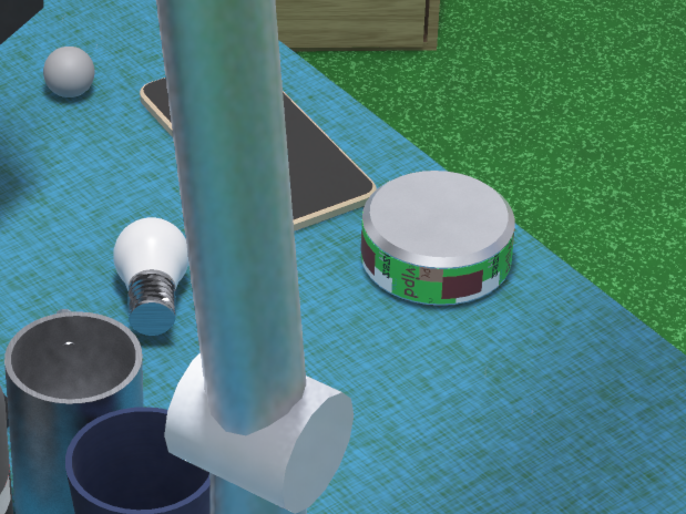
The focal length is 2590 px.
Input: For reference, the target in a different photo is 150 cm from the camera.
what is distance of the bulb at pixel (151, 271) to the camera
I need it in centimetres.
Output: Around 139.6 cm
